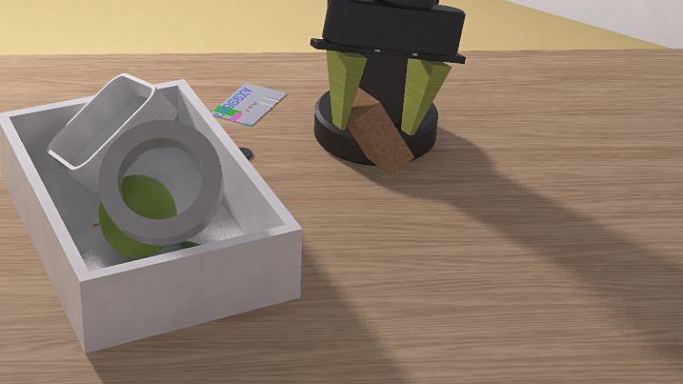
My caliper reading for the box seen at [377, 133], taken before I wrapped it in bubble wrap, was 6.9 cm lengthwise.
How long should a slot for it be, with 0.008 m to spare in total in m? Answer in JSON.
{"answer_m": 0.077}
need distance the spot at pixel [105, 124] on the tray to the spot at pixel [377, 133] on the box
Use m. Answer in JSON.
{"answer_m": 0.397}
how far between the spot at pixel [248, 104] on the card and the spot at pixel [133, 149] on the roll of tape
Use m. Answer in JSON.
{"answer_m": 0.344}
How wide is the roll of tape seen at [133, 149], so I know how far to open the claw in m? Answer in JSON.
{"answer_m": 0.115}
